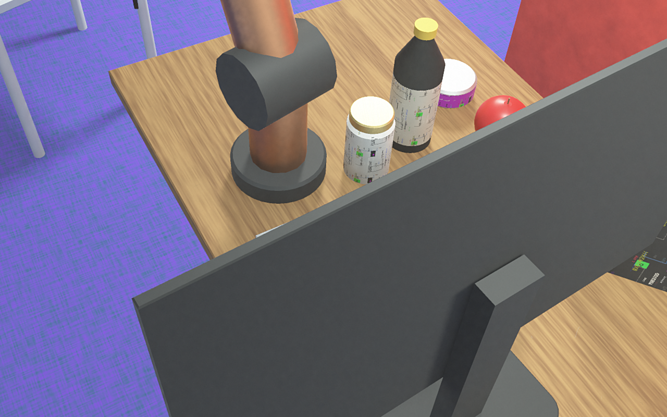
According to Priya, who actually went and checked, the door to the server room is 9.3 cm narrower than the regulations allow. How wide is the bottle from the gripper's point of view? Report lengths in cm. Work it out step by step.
Depth: about 99.6 cm
Edges: (392, 80), (440, 90)
Apparent size = sqrt((440 - 392)^2 + (90 - 80)^2) = 49 px
Focal length: about 730 px
True size = depth * apparent size / focal length = 99.6 * 49 / 730 = 6.7 cm
